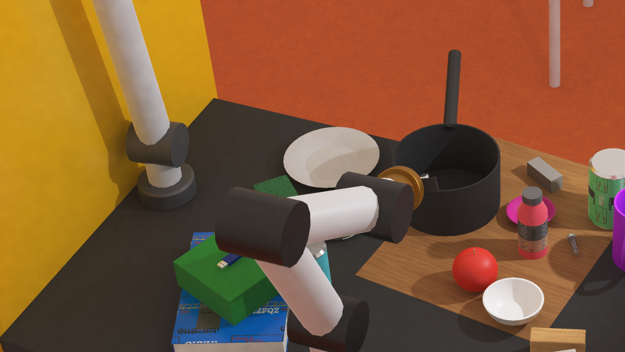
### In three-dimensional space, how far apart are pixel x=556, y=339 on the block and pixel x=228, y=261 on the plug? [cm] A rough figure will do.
49 centimetres.

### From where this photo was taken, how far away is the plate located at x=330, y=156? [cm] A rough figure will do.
249 centimetres.

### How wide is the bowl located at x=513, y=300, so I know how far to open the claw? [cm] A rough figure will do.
9 centimetres.

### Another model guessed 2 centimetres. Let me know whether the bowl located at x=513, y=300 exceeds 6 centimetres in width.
Yes.

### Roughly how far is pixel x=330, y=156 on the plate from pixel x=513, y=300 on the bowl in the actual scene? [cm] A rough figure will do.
47 centimetres.

